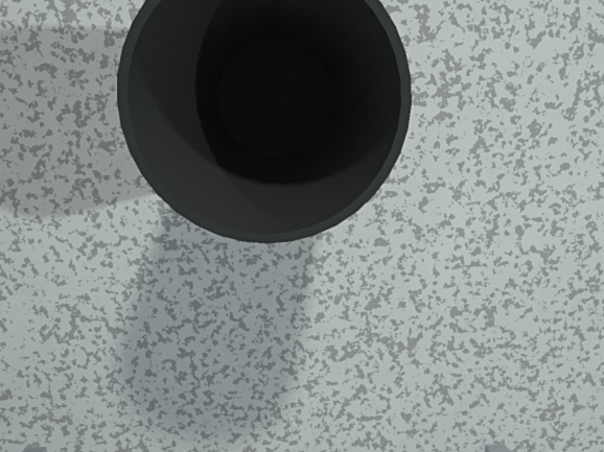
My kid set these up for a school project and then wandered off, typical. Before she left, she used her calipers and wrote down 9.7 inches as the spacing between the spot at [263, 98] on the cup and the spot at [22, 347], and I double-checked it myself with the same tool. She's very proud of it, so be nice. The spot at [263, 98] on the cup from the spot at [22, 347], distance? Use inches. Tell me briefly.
9.7 inches
